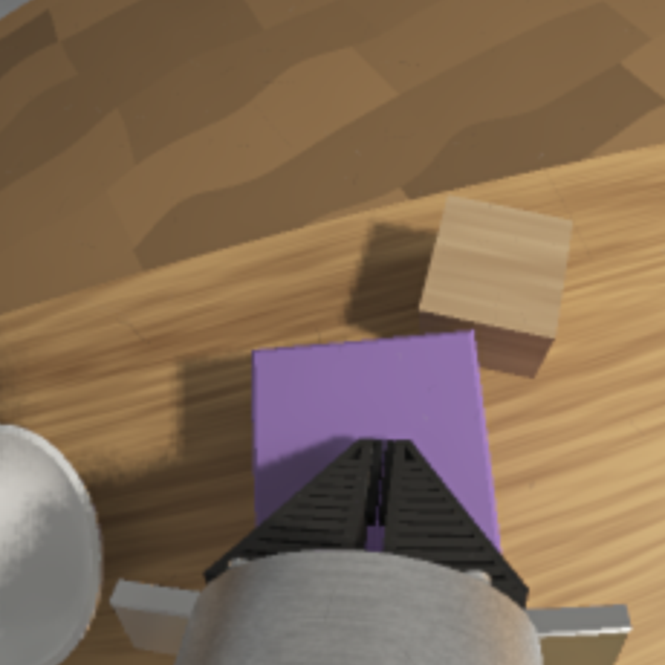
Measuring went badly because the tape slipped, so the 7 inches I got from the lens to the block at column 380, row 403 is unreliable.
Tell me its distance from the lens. 6.3 inches.
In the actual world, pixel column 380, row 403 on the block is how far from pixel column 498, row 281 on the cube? 2.2 inches.
